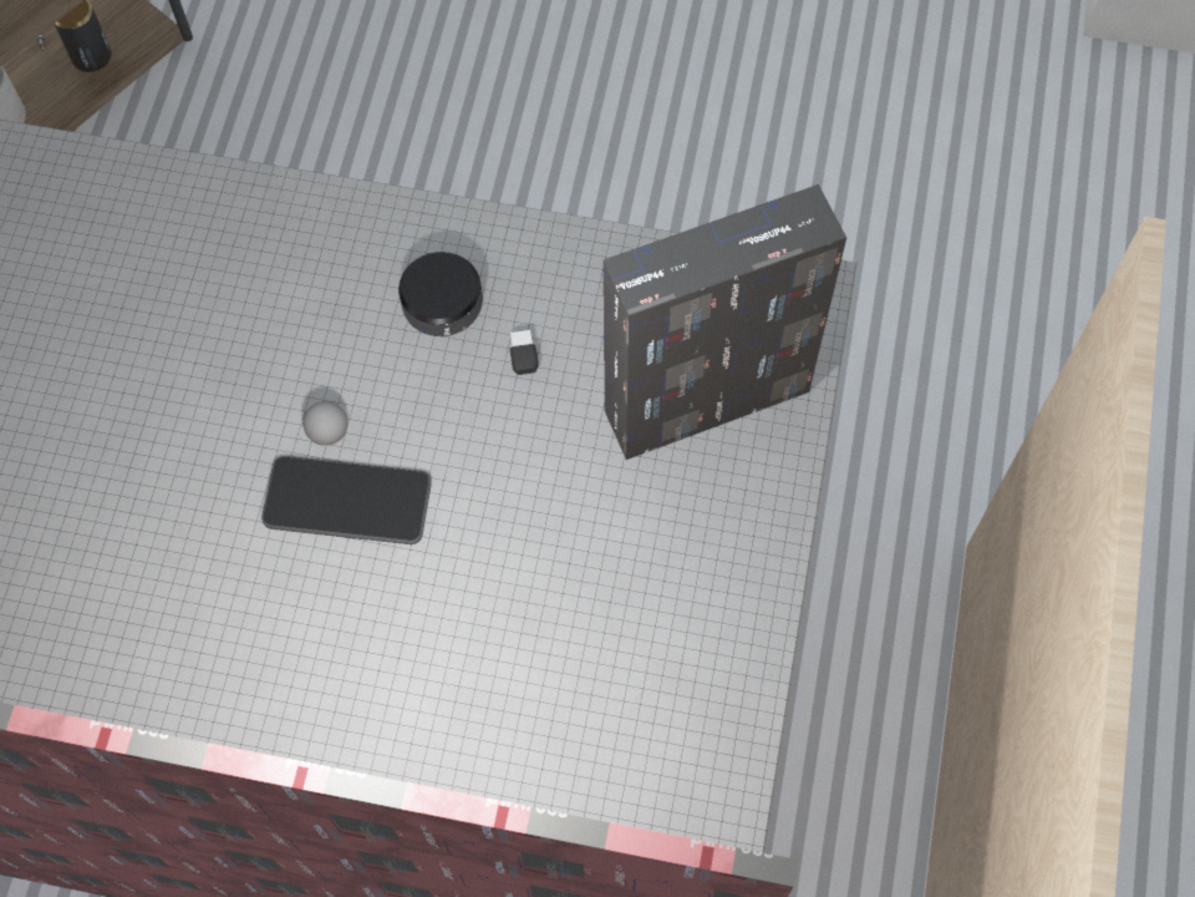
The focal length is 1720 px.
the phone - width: 0.07 m.
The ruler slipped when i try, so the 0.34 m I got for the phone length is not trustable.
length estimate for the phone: 0.16 m.
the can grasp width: 0.09 m.
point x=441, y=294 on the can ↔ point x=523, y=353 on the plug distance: 0.1 m.
